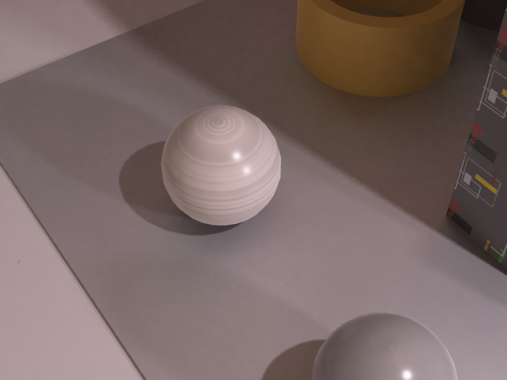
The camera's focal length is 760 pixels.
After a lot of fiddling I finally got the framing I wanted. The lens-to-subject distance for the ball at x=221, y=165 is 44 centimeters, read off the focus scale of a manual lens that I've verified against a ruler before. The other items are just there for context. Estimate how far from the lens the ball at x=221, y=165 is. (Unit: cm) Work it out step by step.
Depth = 44.0 cm, as given
So the depth is 44.0 cm.
